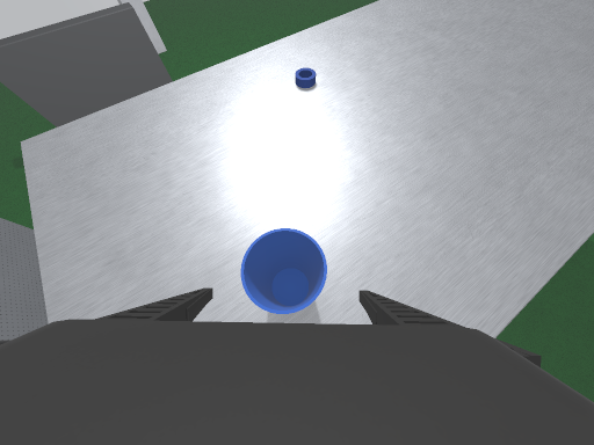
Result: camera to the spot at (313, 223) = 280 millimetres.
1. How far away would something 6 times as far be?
1680 millimetres.
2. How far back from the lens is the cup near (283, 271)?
250 millimetres.
